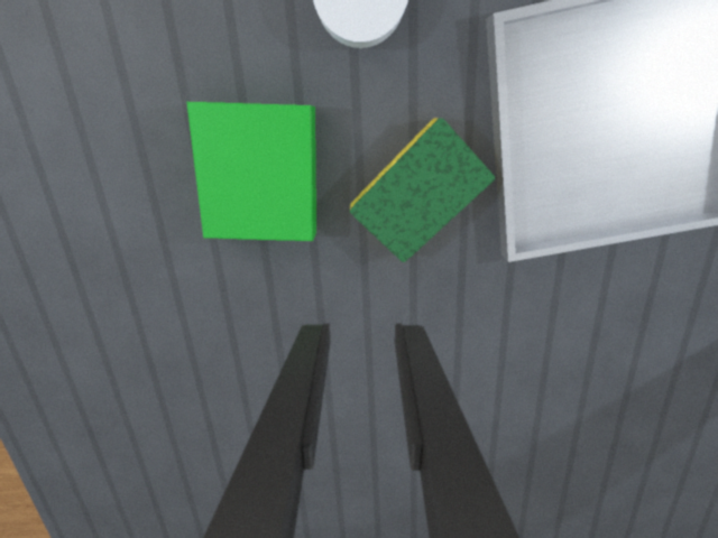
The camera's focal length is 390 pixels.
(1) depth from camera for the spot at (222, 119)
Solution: around 256 millimeters
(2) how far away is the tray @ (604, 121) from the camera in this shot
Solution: around 277 millimeters
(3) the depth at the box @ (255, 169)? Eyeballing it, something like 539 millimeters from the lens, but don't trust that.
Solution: around 267 millimeters
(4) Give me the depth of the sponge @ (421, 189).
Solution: around 274 millimeters
